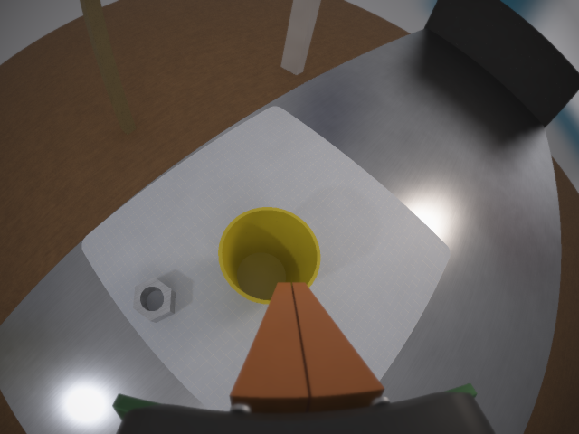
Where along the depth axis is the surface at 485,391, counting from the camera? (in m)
That's 0.251 m.

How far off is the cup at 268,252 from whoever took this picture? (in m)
0.284 m.

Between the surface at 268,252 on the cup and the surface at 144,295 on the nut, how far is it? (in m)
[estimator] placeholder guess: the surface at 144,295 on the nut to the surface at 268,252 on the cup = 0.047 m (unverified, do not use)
The distance is about 0.139 m.

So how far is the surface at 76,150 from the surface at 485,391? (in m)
The distance is about 2.017 m.

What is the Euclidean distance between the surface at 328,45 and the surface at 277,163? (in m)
That's roughly 2.62 m.

